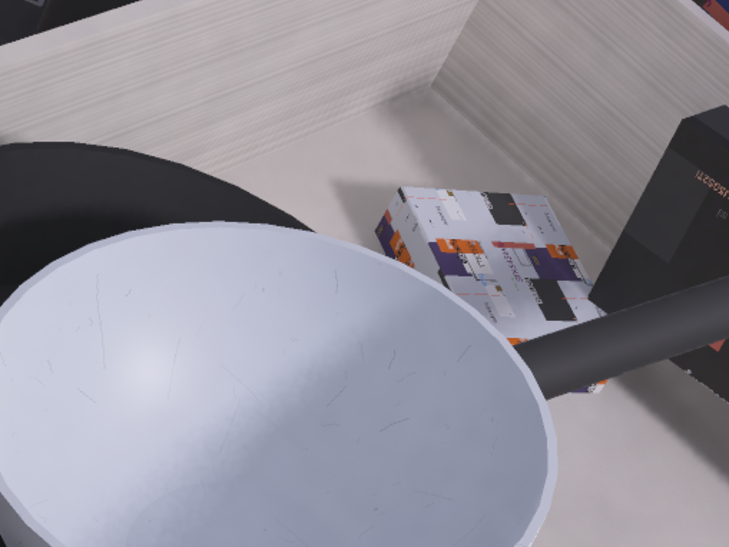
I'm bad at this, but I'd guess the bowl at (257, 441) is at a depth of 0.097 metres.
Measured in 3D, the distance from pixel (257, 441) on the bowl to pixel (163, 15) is 0.171 metres.
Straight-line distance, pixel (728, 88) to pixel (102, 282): 0.358 metres.
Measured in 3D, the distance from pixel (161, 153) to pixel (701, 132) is 0.212 metres.
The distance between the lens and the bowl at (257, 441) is 0.778 metres.
